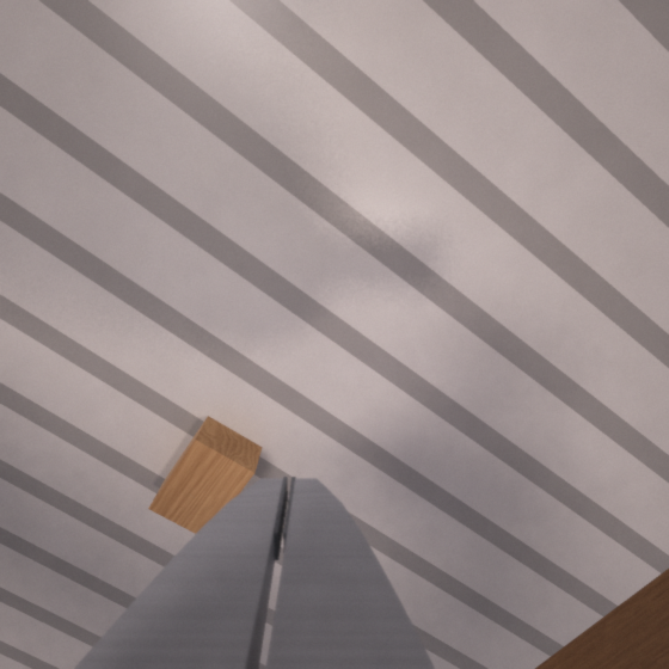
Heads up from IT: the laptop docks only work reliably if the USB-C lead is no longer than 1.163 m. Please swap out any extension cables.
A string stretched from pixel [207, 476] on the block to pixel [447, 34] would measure 0.238 m.
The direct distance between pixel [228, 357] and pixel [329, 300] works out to 0.063 m.
